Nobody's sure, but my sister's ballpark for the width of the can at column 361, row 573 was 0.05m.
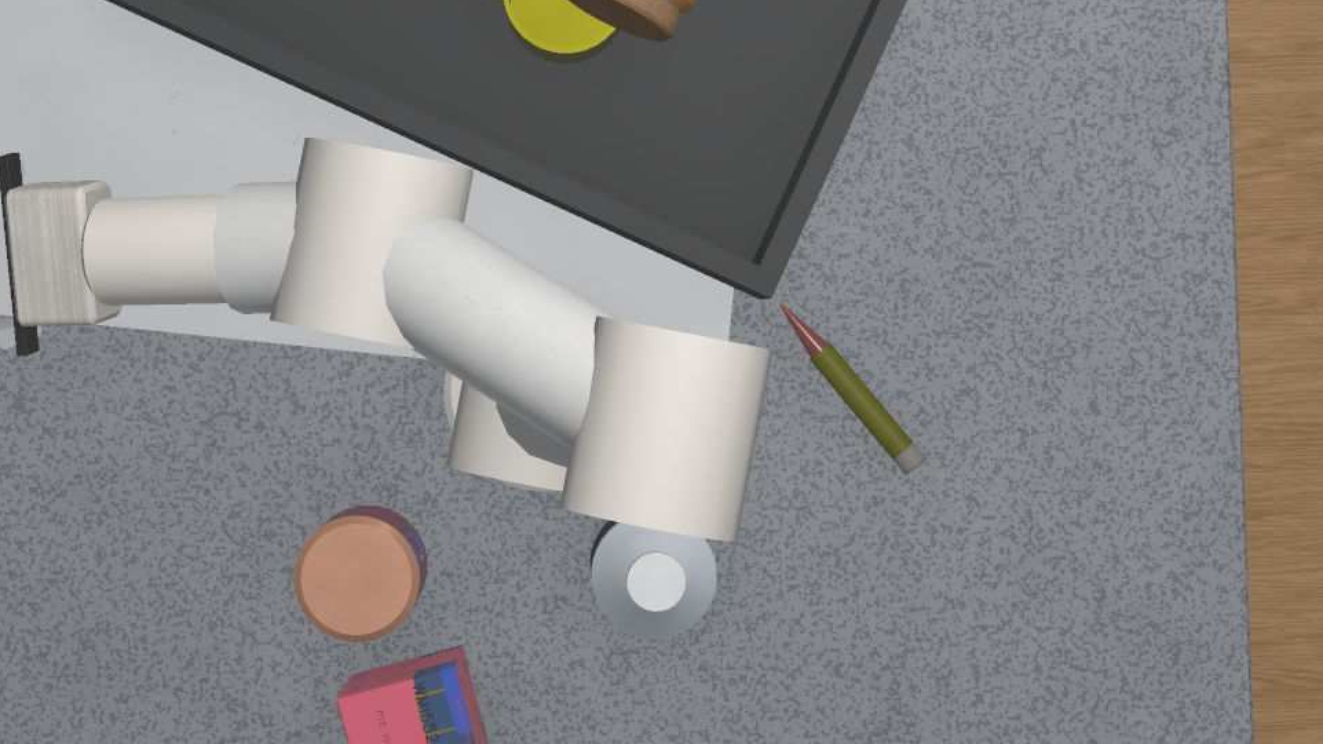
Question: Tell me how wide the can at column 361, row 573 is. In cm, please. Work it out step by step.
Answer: Depth ≈ 204.2 cm
Endpoints: (312, 623), (411, 524)
Size in pixels = √((411 − 312)² + (623 − 524)²) = 140 px
Focal length ≈ 3900 px
Actual size = depth × size in pixels ÷ focal length = 204.2 × 140 ÷ 3900 = 7.3 cm
